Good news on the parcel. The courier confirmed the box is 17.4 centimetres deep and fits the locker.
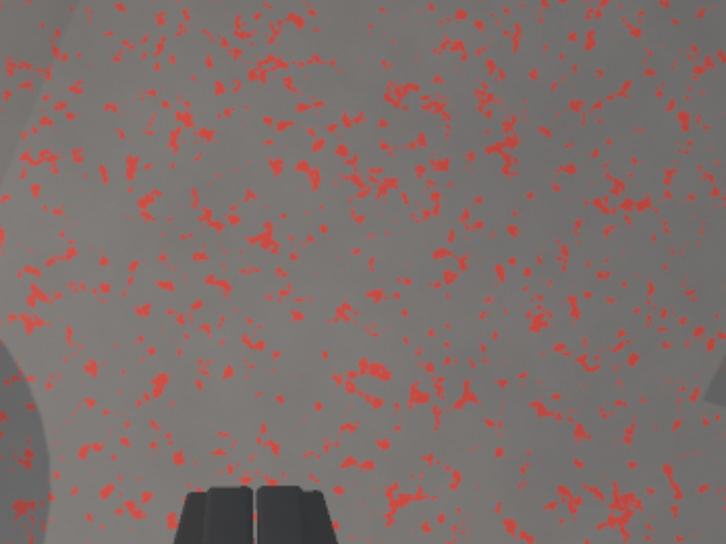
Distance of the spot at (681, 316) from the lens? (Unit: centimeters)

About 31.1 centimetres

